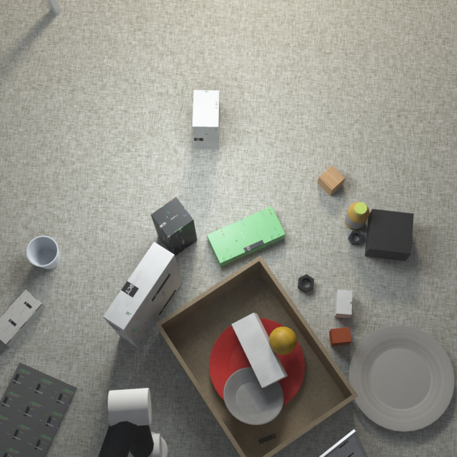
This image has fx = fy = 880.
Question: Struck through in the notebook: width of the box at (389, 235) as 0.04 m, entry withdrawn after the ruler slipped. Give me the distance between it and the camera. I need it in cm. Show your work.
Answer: Physical size ~ 11.0 cm
Edges: (366, 232), (411, 237)
Size in the image = sqrt((411 - 366)**2 + (237 - 232)**2) = 45 px
Depth = focal length * physical size / size in the image = 880 * 11.0 / 45 = 215.1 cm
